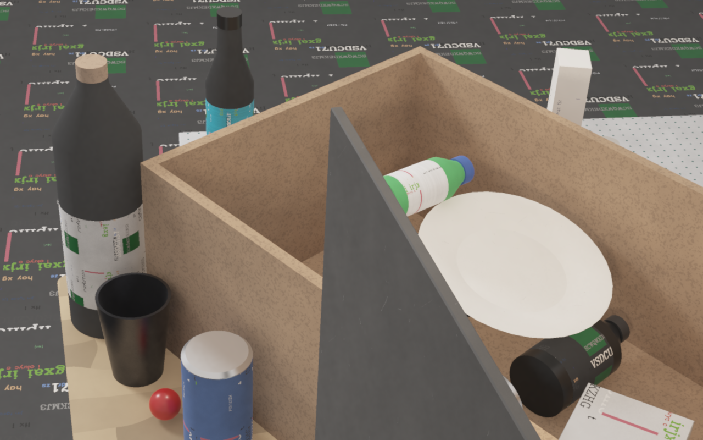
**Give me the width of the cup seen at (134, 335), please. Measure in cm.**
6.5

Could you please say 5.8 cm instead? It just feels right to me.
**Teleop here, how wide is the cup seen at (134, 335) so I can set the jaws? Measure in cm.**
6.5

